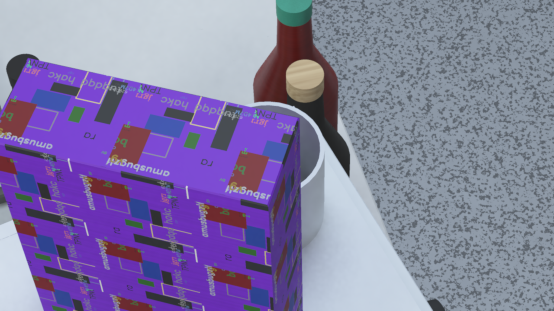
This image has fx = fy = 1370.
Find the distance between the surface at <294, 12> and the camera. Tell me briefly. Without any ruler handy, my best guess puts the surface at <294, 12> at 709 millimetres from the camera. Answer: The depth is 1119 millimetres.
